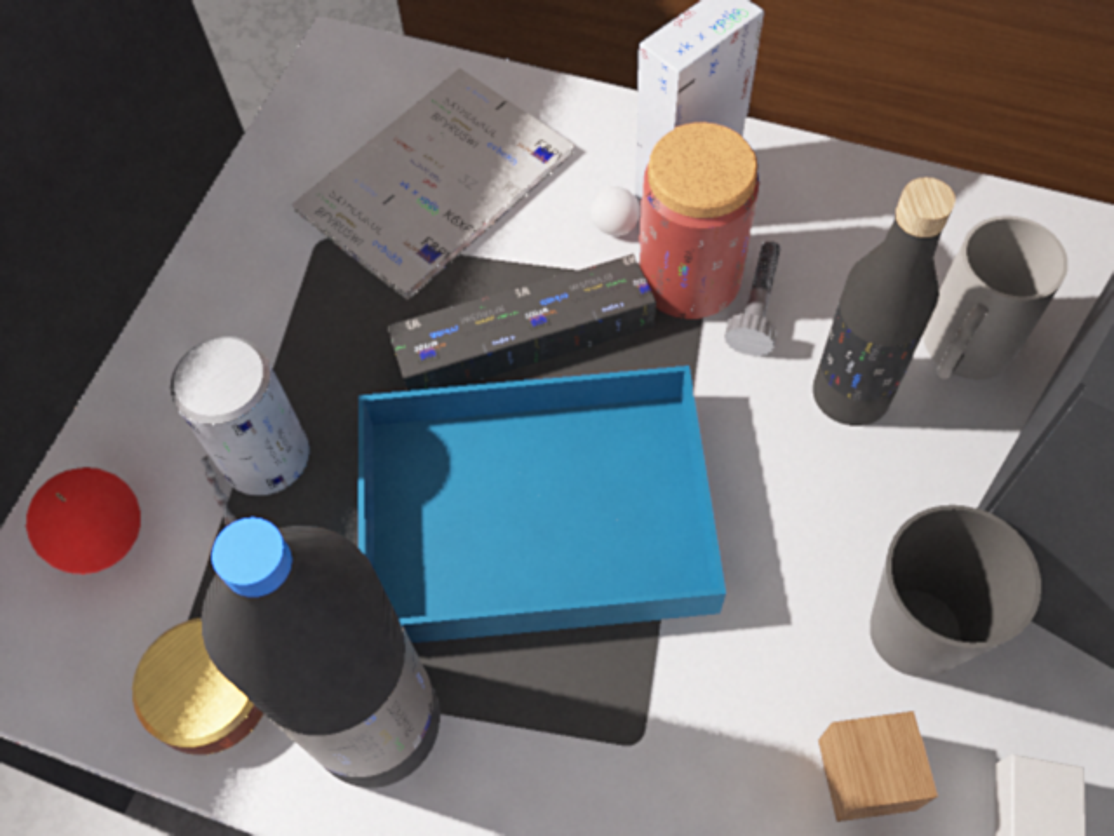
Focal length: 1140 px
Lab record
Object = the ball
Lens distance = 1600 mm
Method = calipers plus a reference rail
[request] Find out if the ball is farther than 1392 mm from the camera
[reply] Yes
